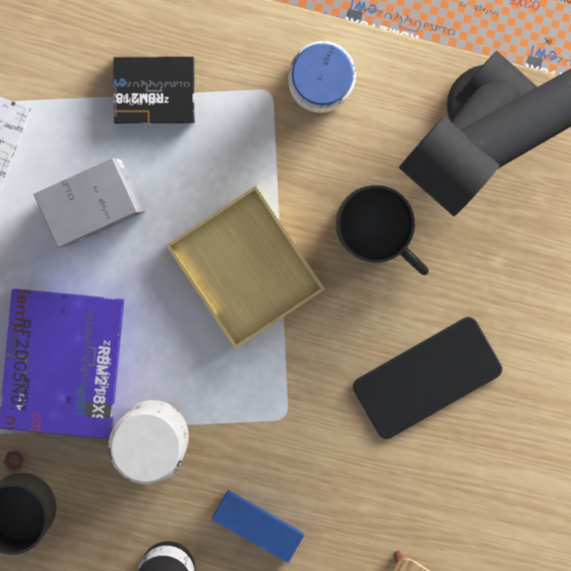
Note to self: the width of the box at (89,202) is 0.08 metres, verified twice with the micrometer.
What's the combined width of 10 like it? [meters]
That would be 0.8 metres.
